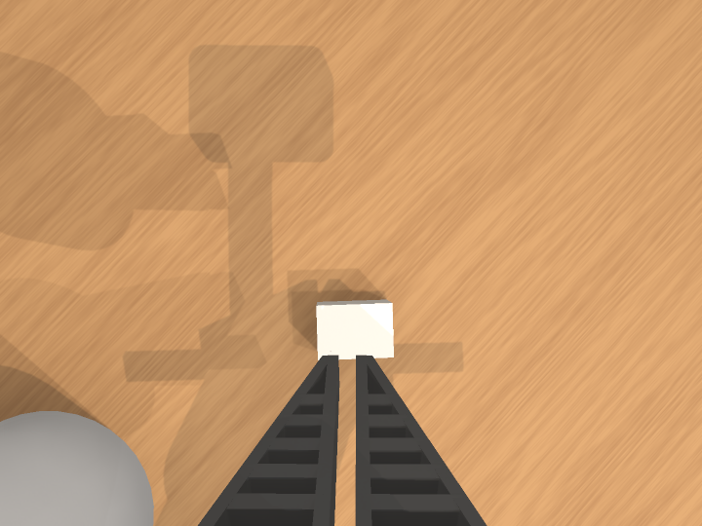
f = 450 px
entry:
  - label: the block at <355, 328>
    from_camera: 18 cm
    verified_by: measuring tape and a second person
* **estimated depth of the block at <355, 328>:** 18 cm.
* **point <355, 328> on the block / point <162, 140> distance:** 11.6 cm.
